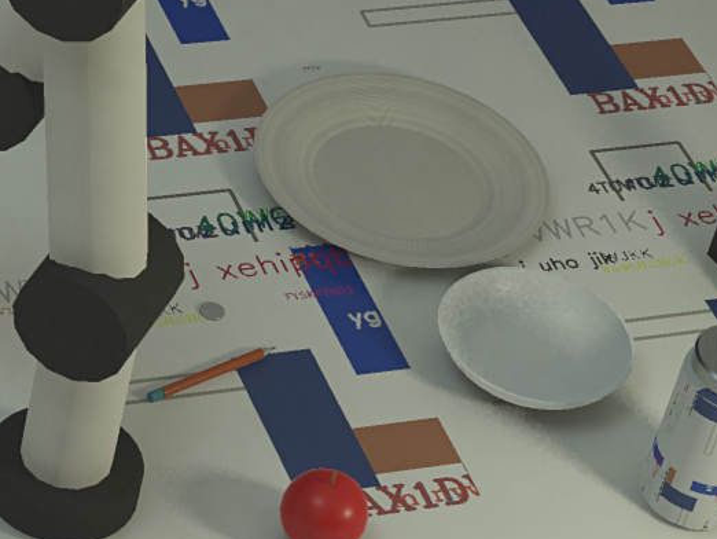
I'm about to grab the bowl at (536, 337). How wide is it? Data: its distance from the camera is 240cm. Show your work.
Distance from the camera = 240.0 cm (your figure)
Edges: (440, 307), (631, 370)
Span in the image = sqrt((631 - 440)**2 + (370 - 307)**2) = 201 px
Focal length ~ 3230 px
True span = distance from the camera * span in the image / focal length = 240.0 * 201 / 3230 = 14.9 cm
